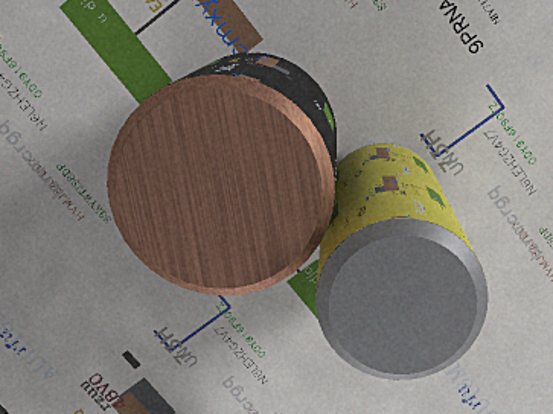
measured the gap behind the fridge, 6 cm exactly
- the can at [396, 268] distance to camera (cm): 24
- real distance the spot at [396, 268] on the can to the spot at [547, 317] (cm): 17
